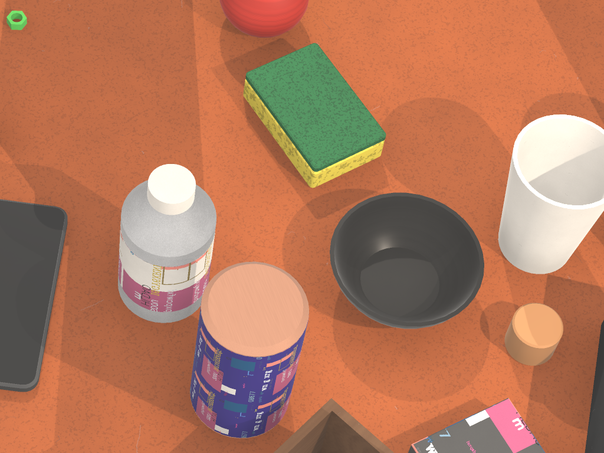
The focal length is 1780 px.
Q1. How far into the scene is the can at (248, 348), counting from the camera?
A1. 41.8 inches

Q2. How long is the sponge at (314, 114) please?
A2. 3.9 inches

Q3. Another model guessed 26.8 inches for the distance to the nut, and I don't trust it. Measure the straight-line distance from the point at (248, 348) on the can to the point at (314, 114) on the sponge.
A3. 10.4 inches

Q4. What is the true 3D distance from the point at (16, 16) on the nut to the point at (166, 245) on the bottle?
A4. 11.3 inches

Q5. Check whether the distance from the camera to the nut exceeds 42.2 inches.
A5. yes

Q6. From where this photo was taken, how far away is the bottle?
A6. 44.4 inches

